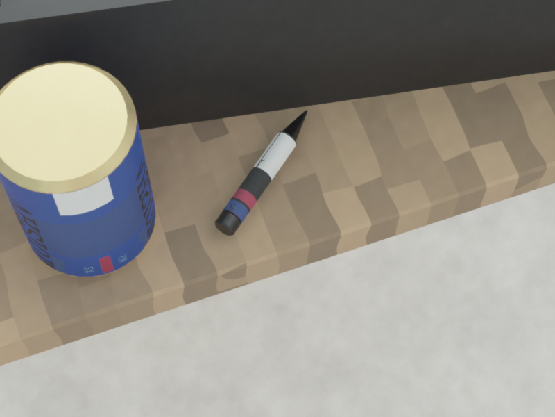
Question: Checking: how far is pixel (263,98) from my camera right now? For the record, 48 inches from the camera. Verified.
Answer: 48 inches

